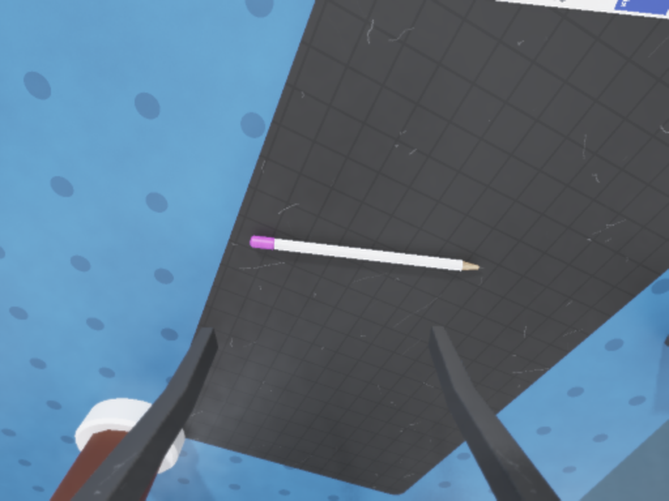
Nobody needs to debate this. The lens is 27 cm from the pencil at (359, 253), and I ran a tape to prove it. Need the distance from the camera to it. 27 cm
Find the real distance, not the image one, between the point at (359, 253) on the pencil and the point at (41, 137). 24.1 cm
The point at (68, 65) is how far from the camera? 21.7 cm
